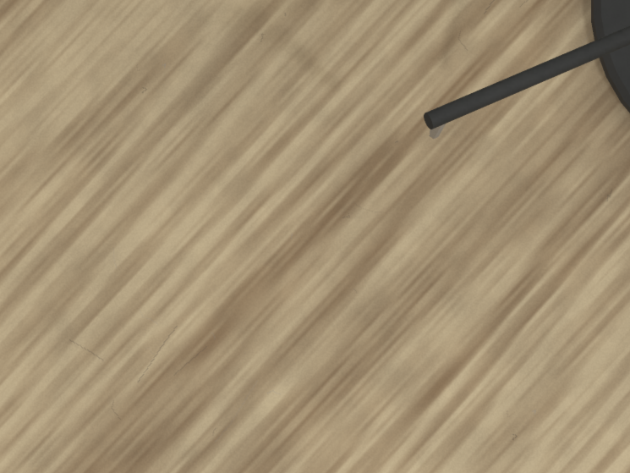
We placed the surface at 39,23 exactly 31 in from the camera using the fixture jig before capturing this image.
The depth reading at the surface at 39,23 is 31 in.
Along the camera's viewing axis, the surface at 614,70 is 30.5 in out.
